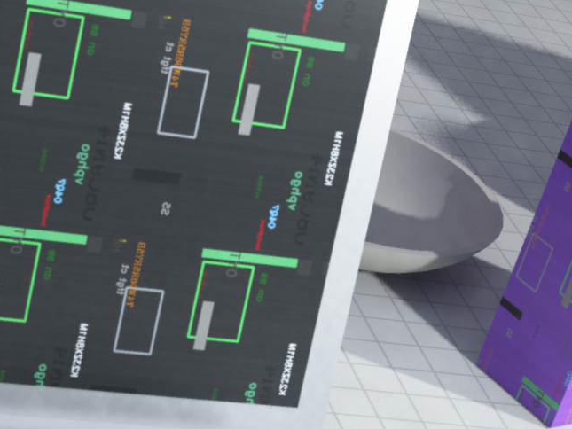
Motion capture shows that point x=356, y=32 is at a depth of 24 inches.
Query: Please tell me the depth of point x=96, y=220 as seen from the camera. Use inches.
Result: 23.5
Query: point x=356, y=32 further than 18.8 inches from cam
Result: Yep.
